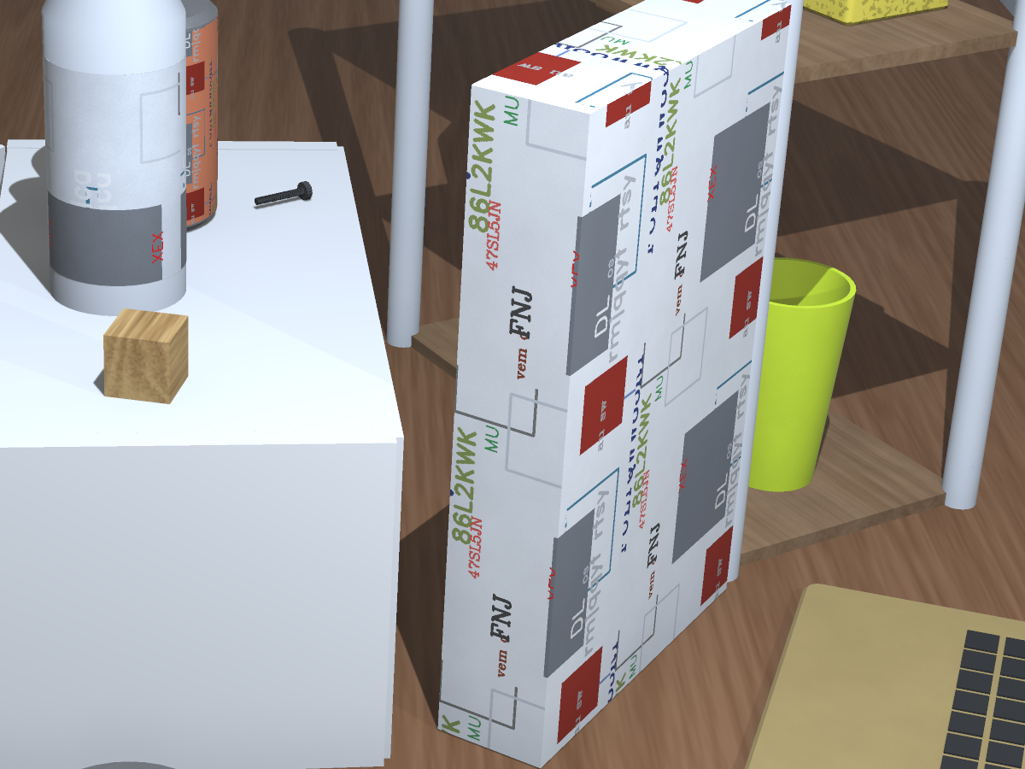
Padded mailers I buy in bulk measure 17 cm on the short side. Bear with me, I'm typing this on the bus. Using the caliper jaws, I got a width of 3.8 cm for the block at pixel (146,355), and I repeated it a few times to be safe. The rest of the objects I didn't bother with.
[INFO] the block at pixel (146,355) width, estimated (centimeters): 3.8
